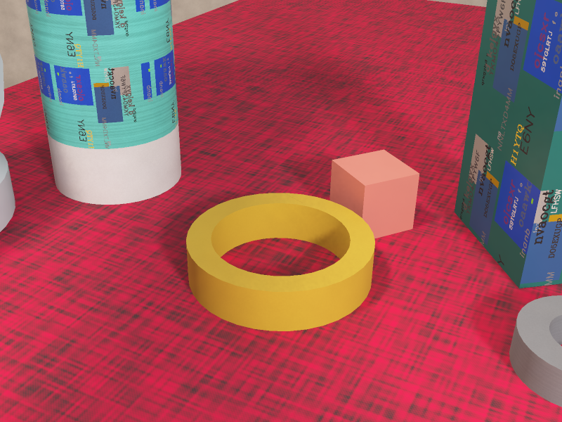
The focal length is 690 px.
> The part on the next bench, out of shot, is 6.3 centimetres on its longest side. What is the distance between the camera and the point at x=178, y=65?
Approximately 72 centimetres.
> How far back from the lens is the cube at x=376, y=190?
Approximately 41 centimetres.
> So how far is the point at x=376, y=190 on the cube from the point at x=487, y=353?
Approximately 12 centimetres.
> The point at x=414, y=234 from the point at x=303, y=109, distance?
Approximately 22 centimetres.
